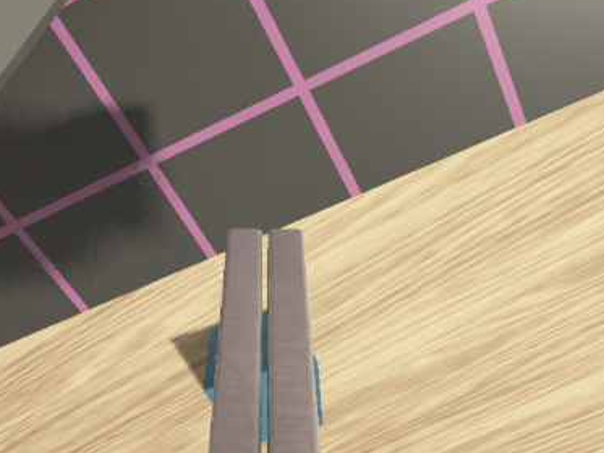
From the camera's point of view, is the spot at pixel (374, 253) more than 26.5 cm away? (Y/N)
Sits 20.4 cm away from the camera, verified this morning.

N

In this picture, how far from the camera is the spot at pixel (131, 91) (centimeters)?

around 17.3 cm

